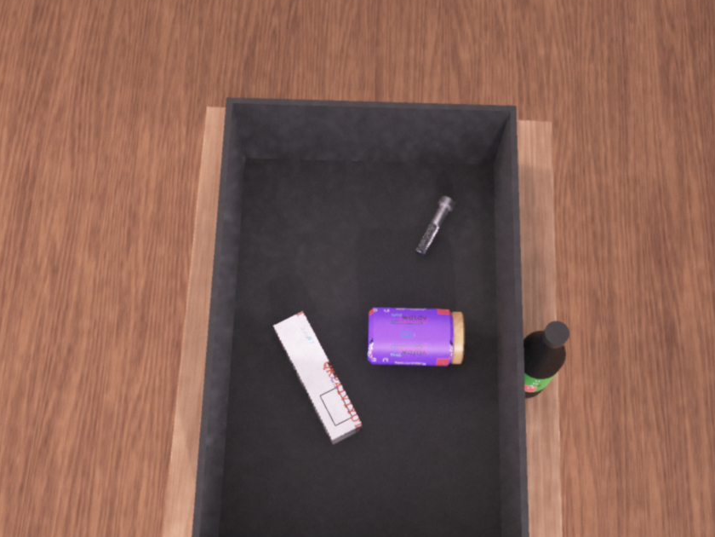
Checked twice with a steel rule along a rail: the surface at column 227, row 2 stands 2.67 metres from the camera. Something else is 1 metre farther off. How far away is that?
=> 3.67 metres
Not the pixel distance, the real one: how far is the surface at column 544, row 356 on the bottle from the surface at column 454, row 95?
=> 1.35 metres
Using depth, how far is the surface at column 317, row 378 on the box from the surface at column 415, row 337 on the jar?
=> 0.16 metres
